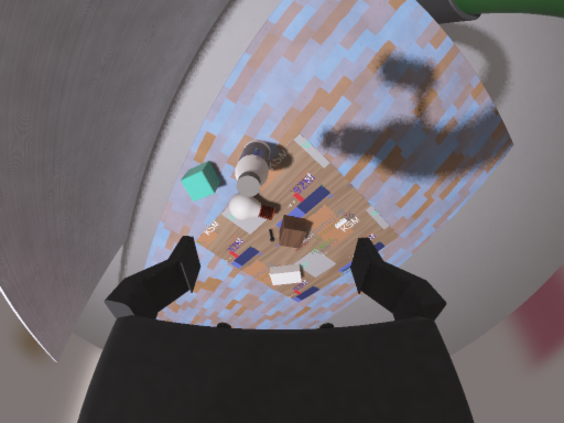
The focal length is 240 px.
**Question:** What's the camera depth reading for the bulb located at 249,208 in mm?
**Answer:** 410 millimeters

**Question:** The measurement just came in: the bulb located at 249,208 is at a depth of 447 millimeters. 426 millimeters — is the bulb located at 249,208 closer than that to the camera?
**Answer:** no

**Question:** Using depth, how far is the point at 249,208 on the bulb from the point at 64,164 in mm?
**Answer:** 507 millimeters

